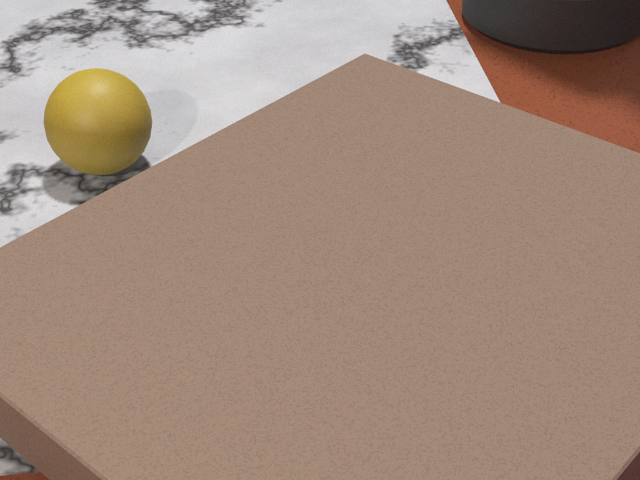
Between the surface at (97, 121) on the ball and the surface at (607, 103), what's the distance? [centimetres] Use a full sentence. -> From the surface at (97, 121) on the ball to the surface at (607, 103) it is 23.9 cm.
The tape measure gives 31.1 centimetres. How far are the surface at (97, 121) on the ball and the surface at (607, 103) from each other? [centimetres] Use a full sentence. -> In the real scene, the surface at (97, 121) on the ball and the surface at (607, 103) are separated by 31.1 cm, point to point.
